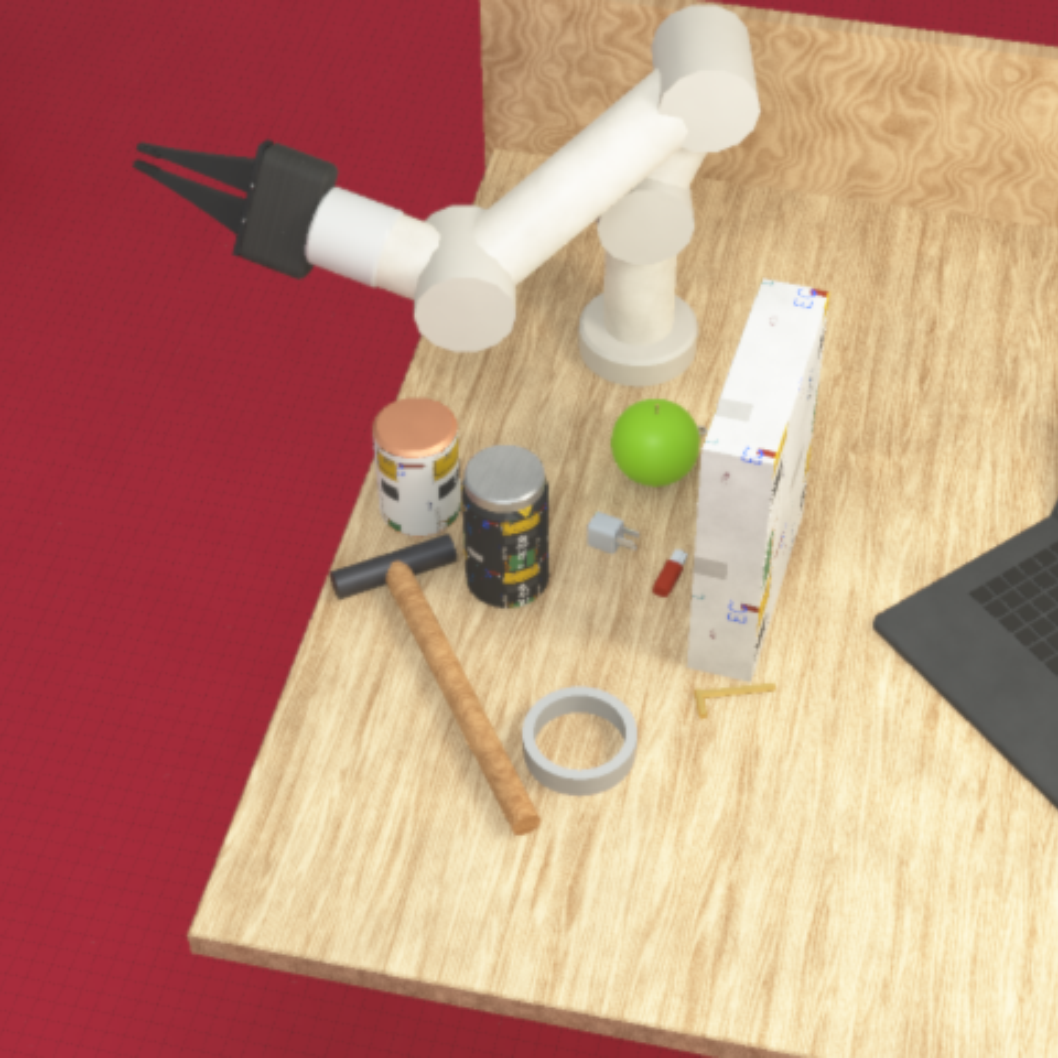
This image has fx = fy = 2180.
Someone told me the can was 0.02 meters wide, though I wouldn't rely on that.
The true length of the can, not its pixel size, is 0.12 meters.
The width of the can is 0.07 meters.
